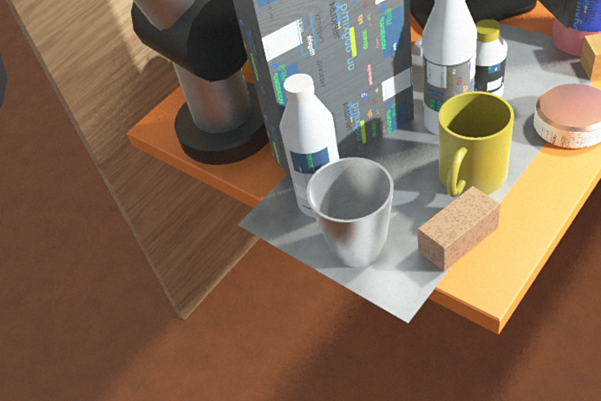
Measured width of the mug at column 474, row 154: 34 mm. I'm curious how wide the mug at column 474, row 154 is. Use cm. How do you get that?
Physical size ≈ 3.4 cm, as given
So the width is 3.4 cm.
